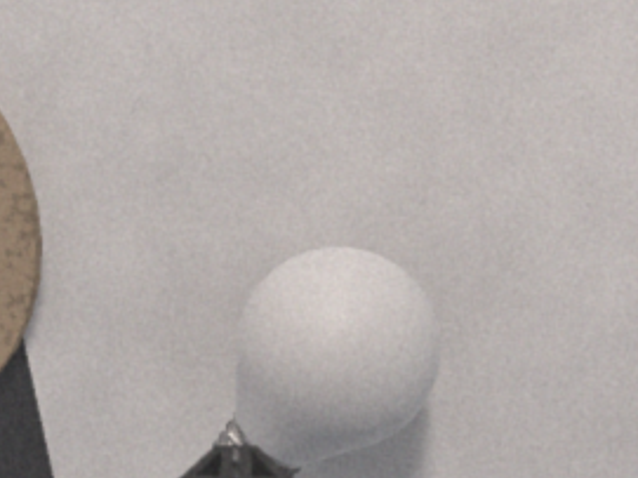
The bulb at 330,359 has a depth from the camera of 0.127 metres.
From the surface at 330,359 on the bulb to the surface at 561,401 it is 0.062 metres.
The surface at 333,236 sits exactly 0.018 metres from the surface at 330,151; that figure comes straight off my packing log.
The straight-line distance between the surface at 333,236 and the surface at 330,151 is 0.018 metres.
